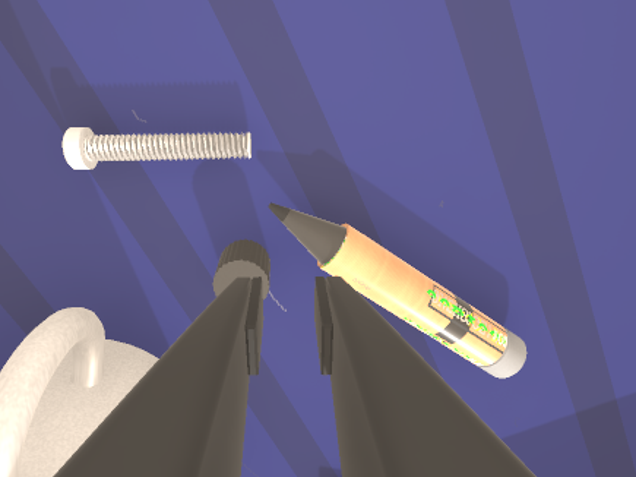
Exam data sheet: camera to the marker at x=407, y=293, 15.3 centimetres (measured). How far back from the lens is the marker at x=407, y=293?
15.3 centimetres
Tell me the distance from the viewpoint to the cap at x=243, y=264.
14.2 centimetres
